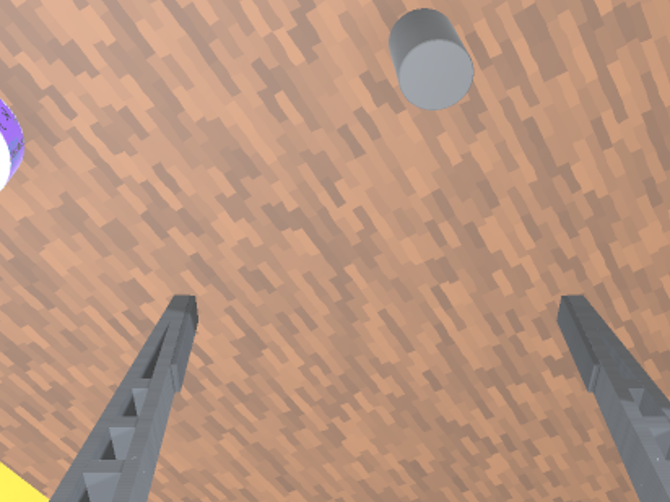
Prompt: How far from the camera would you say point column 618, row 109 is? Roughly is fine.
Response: The depth of point column 618, row 109 is 48 centimetres.

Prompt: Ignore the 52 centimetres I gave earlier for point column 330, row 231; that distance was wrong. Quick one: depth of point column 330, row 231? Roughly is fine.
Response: The camera sees point column 330, row 231 at a depth of 54 centimetres.

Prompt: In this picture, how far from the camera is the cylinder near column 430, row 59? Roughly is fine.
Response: The depth of the cylinder near column 430, row 59 is 39 centimetres.

